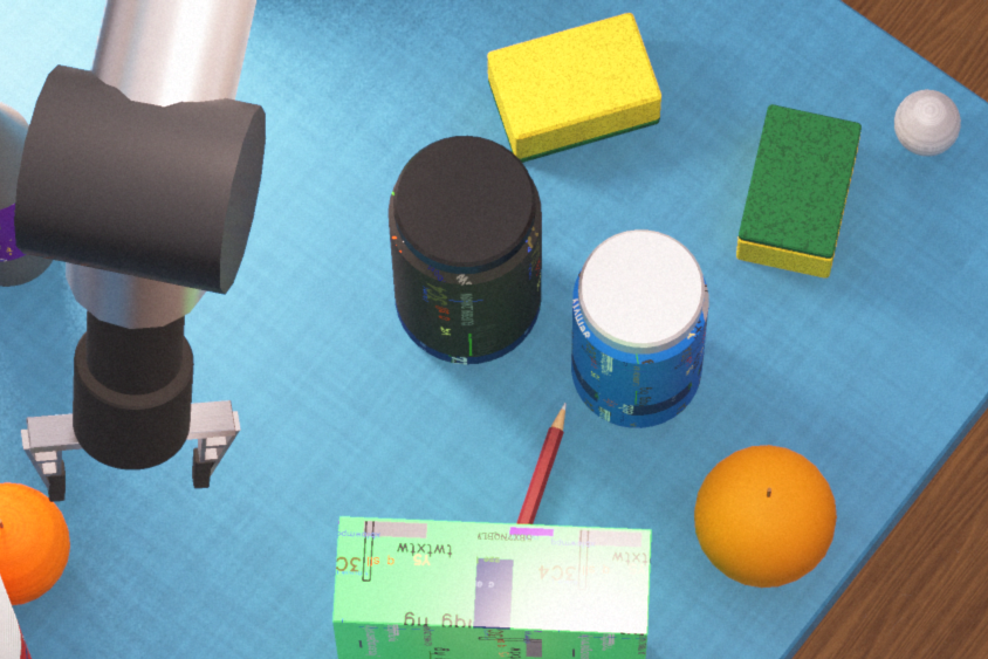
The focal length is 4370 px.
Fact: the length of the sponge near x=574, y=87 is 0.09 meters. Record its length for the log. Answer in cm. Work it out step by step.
Actual size = 9.0 cm, as given
There's nothing to calculate: the length is 9.0 cm.
